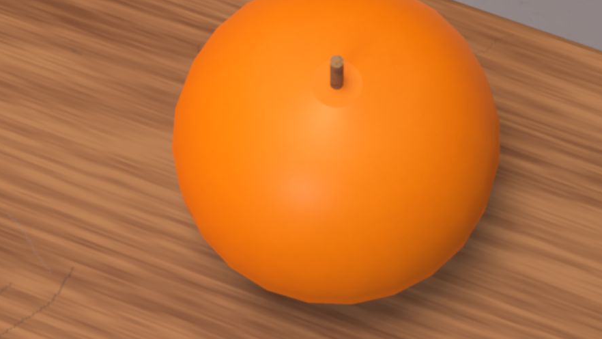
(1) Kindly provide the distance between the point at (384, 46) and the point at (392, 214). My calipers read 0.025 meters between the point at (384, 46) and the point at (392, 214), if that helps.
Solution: 0.025 meters
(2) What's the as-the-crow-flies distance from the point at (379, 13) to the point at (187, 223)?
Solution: around 0.06 meters
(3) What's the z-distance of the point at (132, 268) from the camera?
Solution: around 0.247 meters
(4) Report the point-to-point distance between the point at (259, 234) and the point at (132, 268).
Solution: around 0.045 meters
